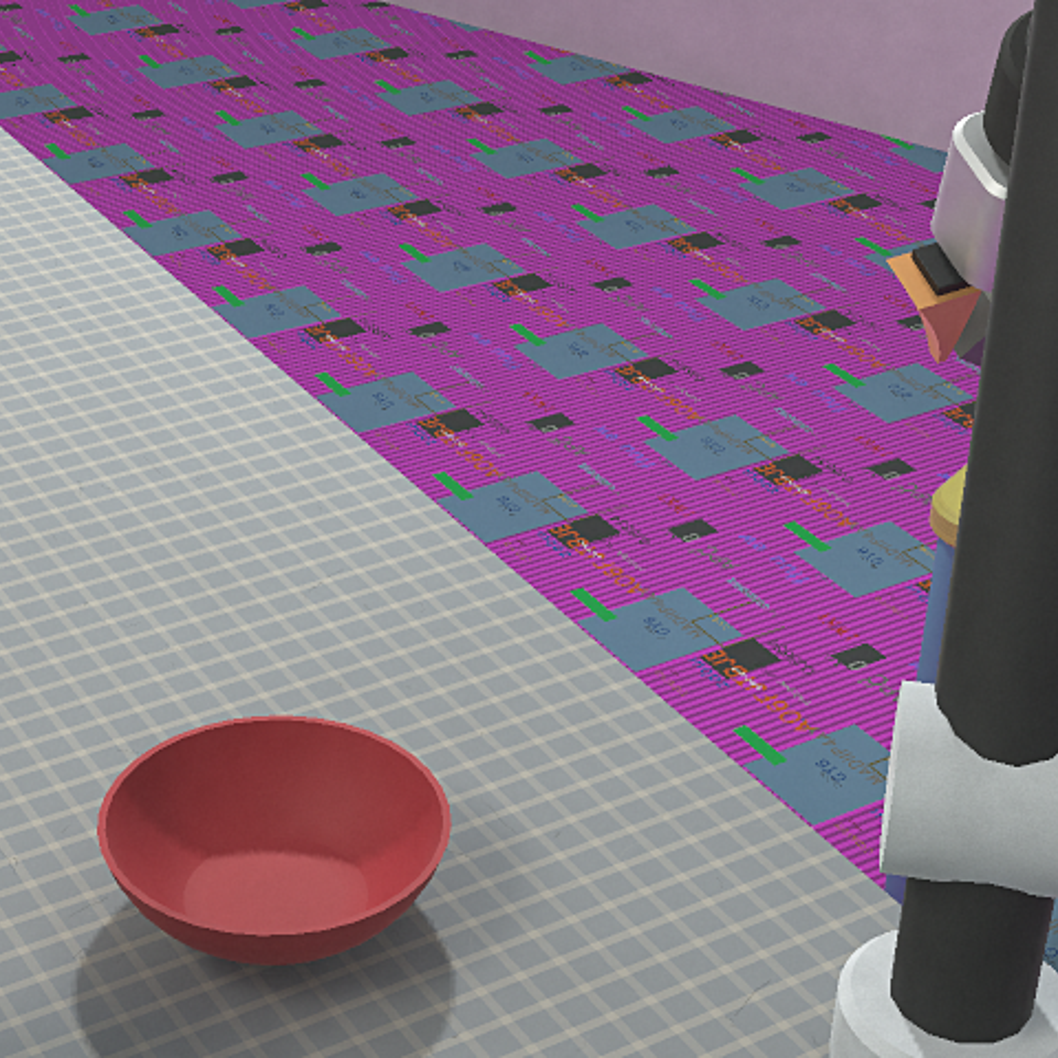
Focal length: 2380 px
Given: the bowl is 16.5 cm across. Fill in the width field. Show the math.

Real span ≈ 16.5 cm (given)
Answer: 16.5 cm
